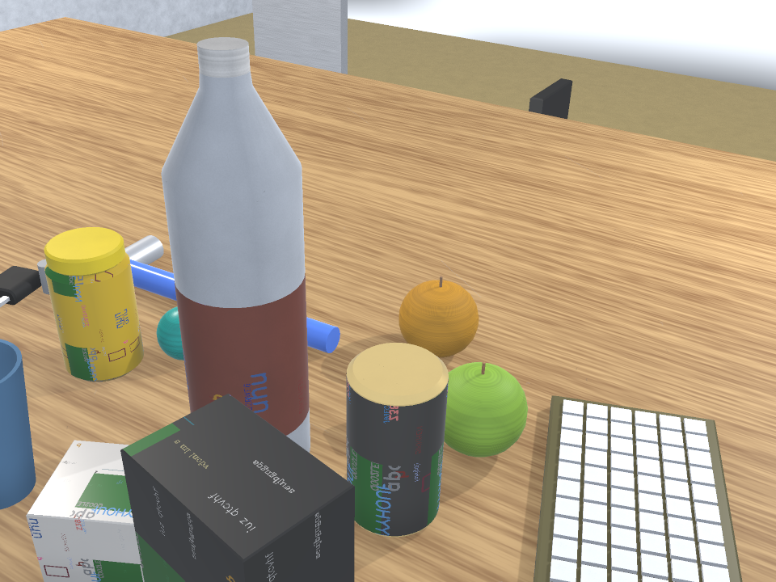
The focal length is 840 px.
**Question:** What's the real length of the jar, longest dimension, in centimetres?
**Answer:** 13.1 cm.

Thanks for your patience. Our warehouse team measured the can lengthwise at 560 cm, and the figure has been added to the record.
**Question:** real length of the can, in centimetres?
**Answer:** I think there's been a mix-up: it looks like 13.2 cm, not 560 cm.

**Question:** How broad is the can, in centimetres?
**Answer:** 6.3 cm.

